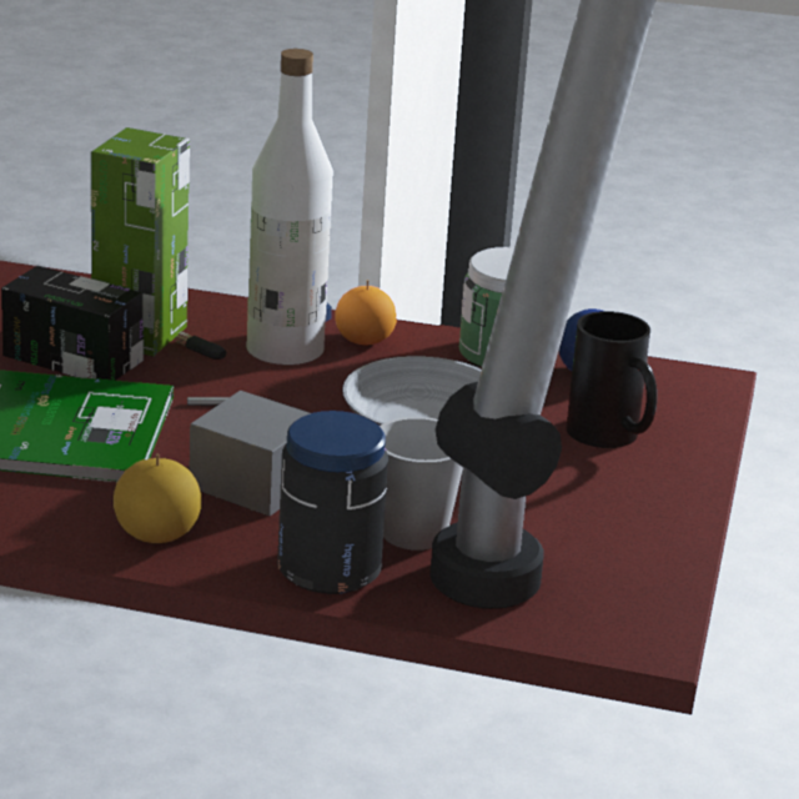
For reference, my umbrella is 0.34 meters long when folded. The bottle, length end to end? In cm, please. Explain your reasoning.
Distance ~ 207.3 cm
Edges: (285, 364), (296, 49)
Size in pixels = sqrt((296 - 285)**2 + (364 - 49)**2) = 315 px
Focal length ~ 2200 px
True size = distance * size in pixels / focal length = 207.3 * 315 / 2200 = 29.7 cm
